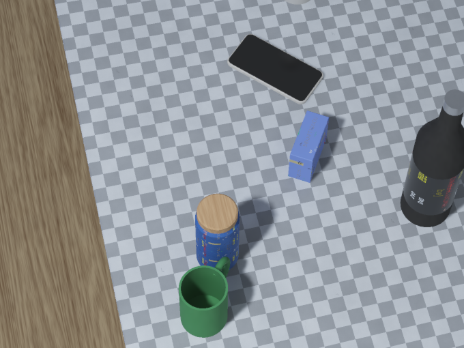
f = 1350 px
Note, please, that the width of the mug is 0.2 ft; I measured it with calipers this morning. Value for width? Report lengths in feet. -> 0.2
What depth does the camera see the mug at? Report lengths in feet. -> 5.7
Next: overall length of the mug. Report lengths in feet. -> 0.3
